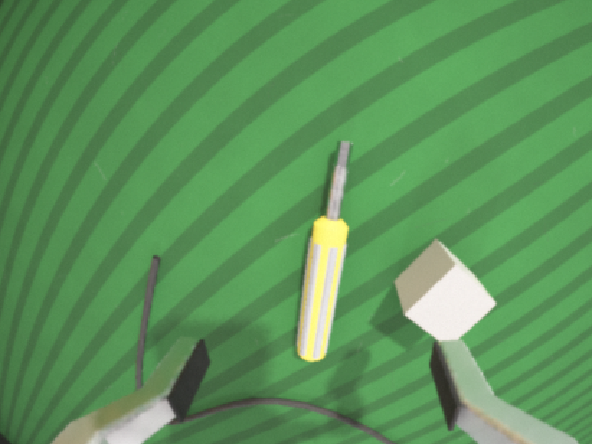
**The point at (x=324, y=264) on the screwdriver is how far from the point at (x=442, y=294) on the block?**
50 mm

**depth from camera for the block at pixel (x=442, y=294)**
112 mm

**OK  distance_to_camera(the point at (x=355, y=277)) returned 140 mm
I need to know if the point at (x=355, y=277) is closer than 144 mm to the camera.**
yes

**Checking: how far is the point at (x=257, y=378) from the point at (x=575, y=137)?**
213 mm

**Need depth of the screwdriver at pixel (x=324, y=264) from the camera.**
125 mm

